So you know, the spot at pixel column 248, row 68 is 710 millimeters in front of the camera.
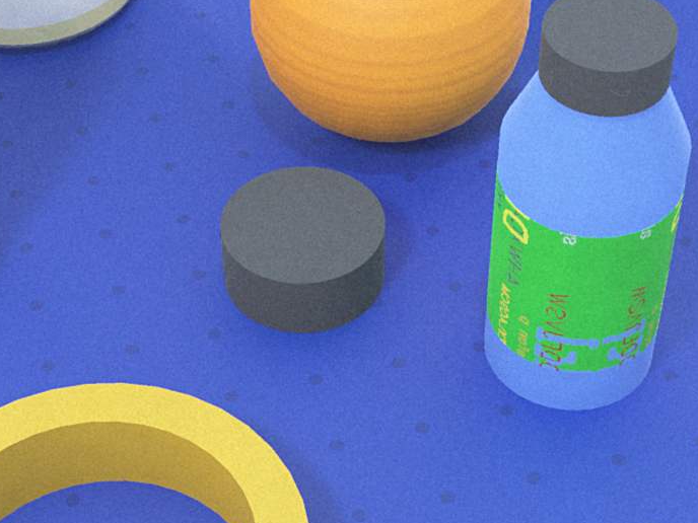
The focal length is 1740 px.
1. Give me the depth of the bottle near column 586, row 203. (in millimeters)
516 millimeters
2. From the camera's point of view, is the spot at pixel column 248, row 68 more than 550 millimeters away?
yes
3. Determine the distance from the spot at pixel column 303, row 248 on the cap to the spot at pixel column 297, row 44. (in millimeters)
77 millimeters
